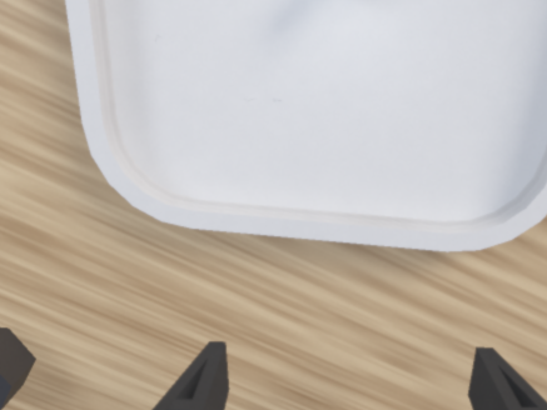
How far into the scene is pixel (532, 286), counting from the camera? about 13.4 cm
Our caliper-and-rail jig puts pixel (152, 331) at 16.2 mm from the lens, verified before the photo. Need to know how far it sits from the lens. I think there's been a mix-up: it looks like 16.2 cm, not 16.2 mm.
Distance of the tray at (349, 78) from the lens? about 11.7 cm
